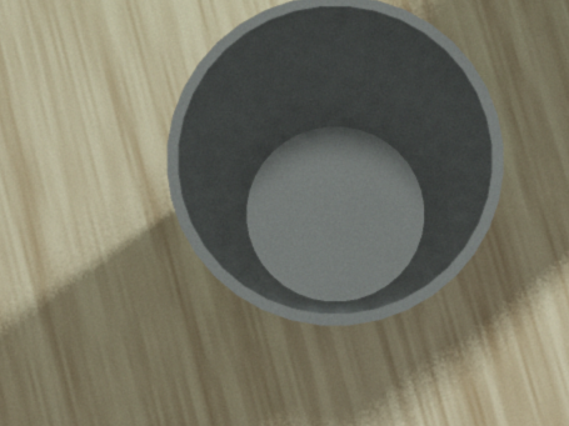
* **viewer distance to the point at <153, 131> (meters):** 0.541
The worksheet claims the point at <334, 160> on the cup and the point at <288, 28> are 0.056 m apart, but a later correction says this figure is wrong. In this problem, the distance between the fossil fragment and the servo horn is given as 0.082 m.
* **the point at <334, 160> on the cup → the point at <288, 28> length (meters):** 0.085
